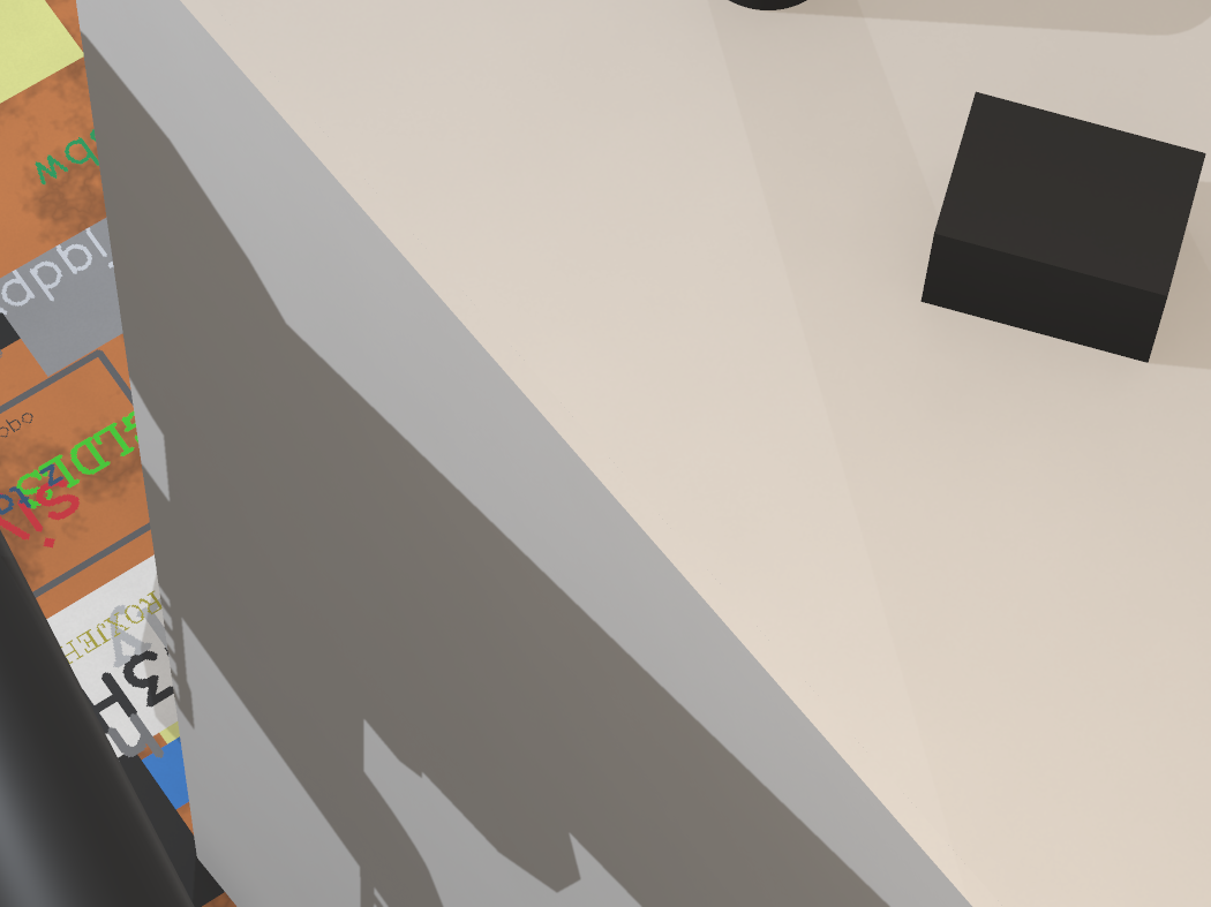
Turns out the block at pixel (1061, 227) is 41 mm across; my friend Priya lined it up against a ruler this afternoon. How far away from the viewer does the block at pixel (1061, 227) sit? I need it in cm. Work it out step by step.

Actual span ≈ 4.1 cm (your figure)
Endpoints: (946, 195), (1177, 258)
Span in the image = sqrt((1177 - 946)^2 + (258 - 195)^2) = 239 px
Focal length ≈ 4810 px
Depth = focal length * actual span / span in the image = 4810 * 4.1 / 239 = 82.5 cm
